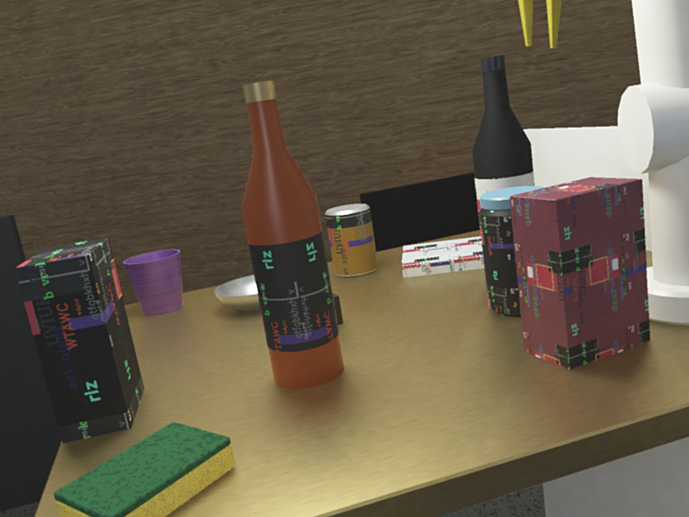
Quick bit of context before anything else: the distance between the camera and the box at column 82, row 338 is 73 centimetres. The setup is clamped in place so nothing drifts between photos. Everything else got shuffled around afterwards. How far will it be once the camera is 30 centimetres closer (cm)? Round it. 43 centimetres
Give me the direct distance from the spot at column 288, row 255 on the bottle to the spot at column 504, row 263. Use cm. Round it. 33 centimetres
